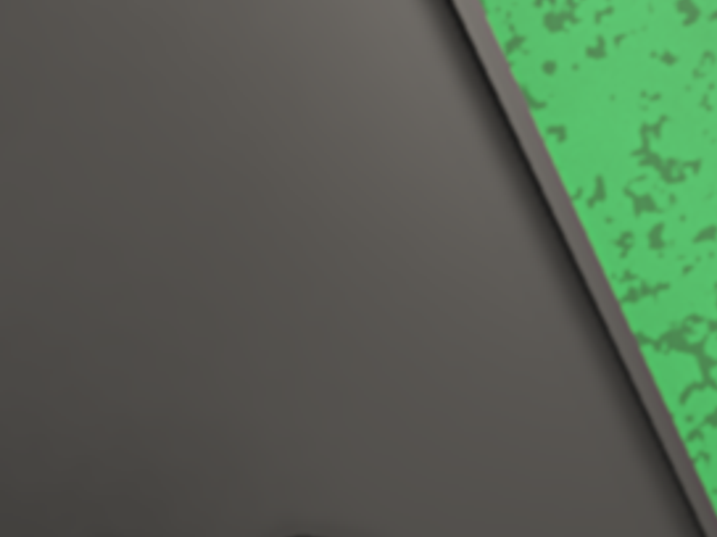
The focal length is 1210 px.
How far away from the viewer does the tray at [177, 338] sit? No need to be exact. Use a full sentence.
The camera sees the tray at [177, 338] at a depth of 7 inches.
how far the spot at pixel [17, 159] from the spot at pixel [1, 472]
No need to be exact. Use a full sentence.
From the spot at pixel [17, 159] to the spot at pixel [1, 472] it is 2 inches.
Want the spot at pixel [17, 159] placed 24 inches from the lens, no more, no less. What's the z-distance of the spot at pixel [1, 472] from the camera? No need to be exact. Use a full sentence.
Relative to the camera, the spot at pixel [1, 472] sits at a depth of 8 inches.
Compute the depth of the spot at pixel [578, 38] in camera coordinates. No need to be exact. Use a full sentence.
The camera is separated from the spot at pixel [578, 38] by 7 inches.
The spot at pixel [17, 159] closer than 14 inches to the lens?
Yes
